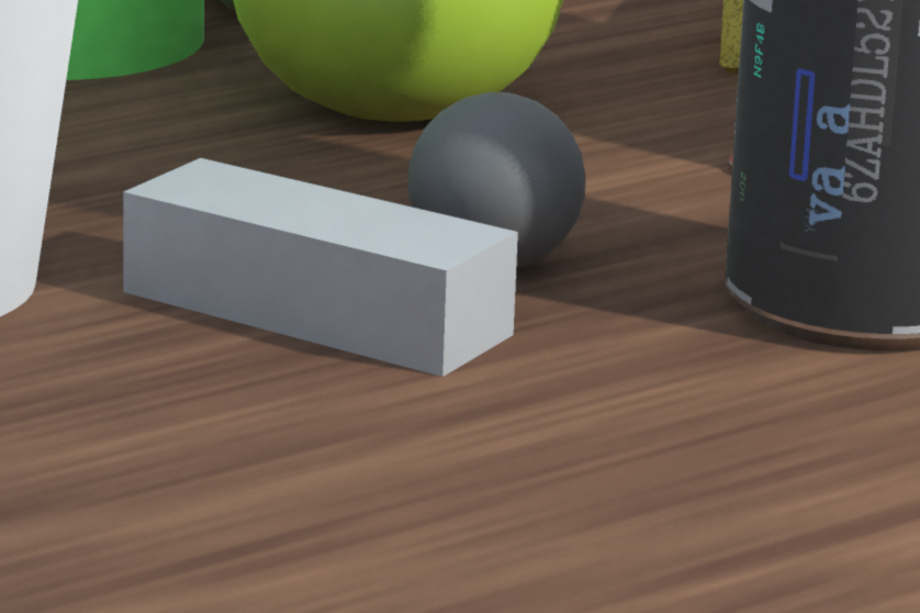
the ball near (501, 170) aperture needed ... 3.5 centimeters
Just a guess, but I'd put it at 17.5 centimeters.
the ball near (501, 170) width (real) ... 3.5 centimeters
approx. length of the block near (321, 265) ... 7.8 centimeters
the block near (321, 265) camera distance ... 59.4 centimeters
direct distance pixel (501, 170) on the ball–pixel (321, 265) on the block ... 4.6 centimeters
